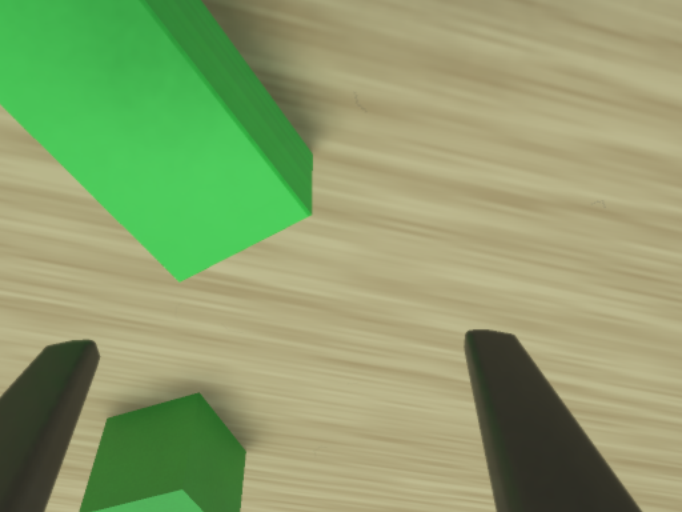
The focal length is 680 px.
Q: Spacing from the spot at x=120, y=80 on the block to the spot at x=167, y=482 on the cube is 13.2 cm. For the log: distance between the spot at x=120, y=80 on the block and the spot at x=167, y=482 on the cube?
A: It comes to 13.2 cm.
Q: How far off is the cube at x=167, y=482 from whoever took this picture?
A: Depth: 21.2 cm.
